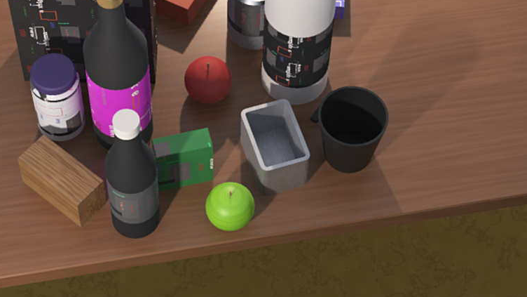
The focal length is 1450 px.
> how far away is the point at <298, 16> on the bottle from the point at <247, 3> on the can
14 cm.
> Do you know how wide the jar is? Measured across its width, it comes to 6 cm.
6 cm.
